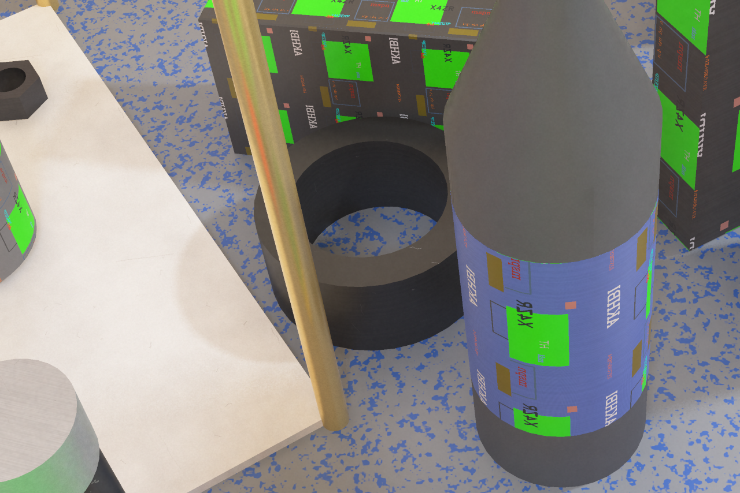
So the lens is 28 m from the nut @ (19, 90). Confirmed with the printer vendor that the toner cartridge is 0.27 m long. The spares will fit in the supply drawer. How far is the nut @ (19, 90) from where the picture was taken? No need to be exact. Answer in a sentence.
It looks closer to 0.78 m, so I'd double-check that 28 m.
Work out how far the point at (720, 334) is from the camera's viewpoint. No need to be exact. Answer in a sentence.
That's 0.63 m.
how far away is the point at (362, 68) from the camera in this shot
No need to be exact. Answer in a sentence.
I'd estimate 0.68 m.
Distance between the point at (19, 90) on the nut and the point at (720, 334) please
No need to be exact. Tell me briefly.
About 0.41 m.
